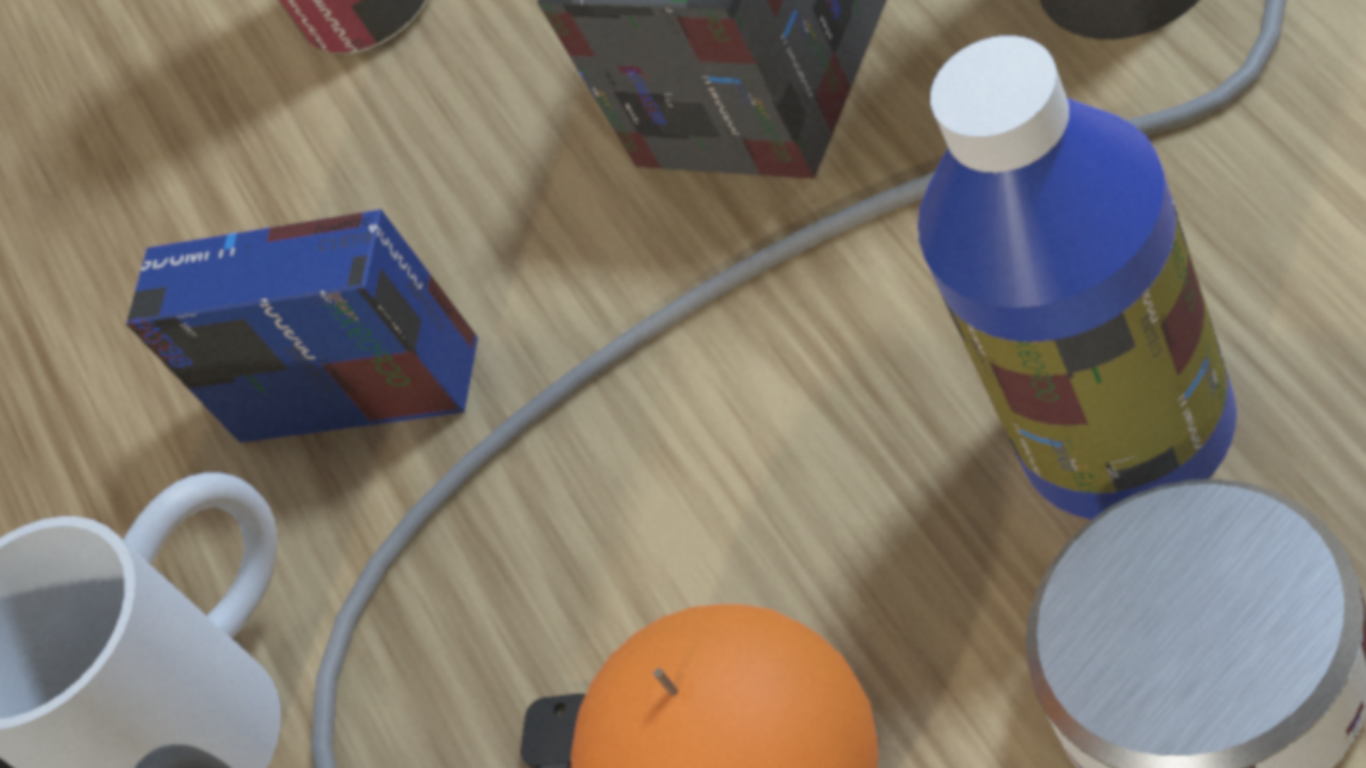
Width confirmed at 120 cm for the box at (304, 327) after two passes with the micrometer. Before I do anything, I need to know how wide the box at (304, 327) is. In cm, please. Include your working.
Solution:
120 cm can't be right, so I'll go by the picture.
Distance ≈ 72.6 cm
Endpoints: (150, 348), (454, 306)
Apparent size = √((454 − 150)² + (348 − 306)²) = 307 px
Focal length ≈ 2360 px
Actual size = distance × apparent size / focal length = 72.6 × 307 / 2360 = 9.4 cm
